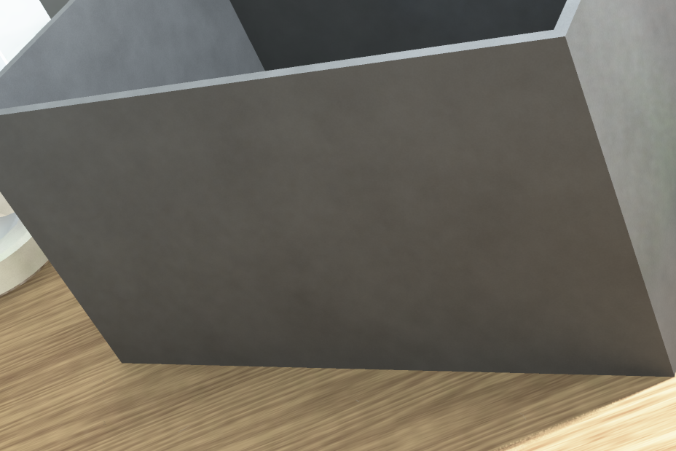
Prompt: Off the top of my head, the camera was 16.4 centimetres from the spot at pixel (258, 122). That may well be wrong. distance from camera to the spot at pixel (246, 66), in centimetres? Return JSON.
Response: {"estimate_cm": 96.1}

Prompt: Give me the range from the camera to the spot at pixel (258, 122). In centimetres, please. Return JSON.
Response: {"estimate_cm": 60.2}

